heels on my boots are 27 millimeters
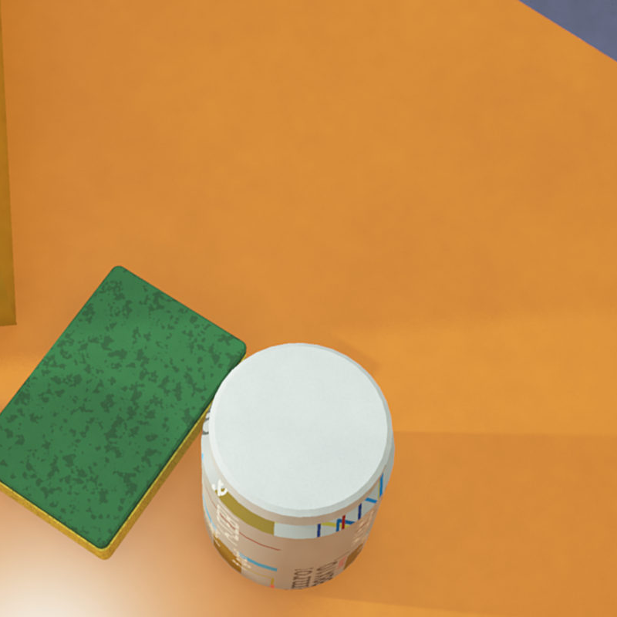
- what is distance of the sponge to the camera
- In camera coordinates, the sponge has a depth of 602 millimeters.
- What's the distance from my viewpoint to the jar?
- The distance between the lens and the jar is 509 millimeters.
